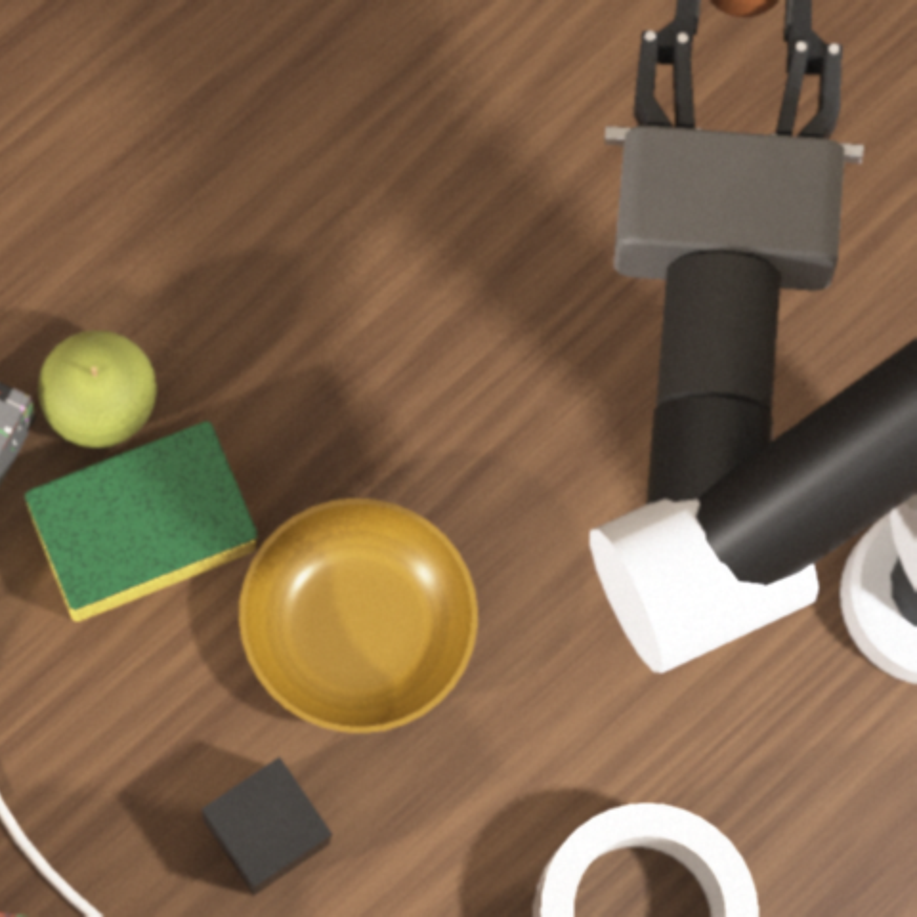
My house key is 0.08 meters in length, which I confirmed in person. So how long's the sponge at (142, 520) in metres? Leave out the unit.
0.1
